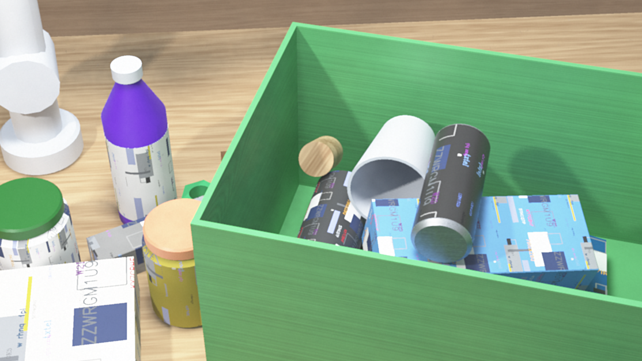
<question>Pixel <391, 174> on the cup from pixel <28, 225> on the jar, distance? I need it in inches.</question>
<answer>14.1</answer>
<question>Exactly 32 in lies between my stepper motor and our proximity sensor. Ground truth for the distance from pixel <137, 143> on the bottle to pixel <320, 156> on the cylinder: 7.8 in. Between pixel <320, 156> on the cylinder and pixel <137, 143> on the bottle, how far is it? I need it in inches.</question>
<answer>7.8</answer>
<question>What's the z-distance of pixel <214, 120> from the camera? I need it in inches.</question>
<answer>50.9</answer>
